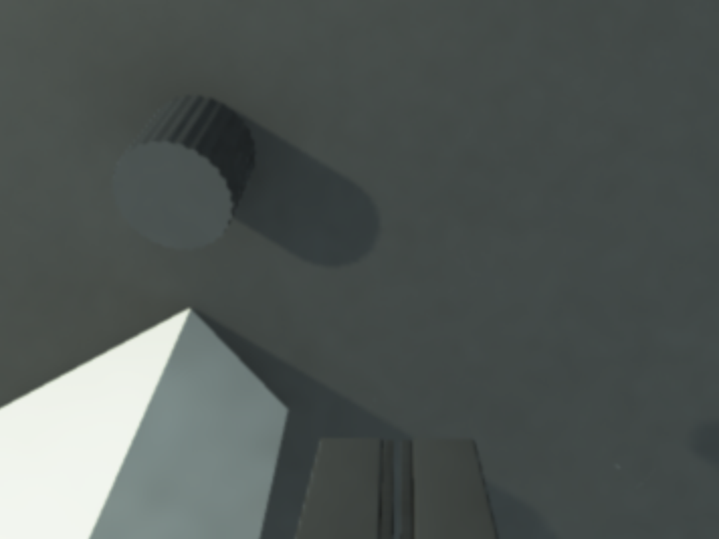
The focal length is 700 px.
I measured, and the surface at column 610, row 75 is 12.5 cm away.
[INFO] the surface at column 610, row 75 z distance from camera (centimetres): 12.5
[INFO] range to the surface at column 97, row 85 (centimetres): 13.4
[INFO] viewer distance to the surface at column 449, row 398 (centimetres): 17.1
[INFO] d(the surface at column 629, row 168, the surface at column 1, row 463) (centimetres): 14.7
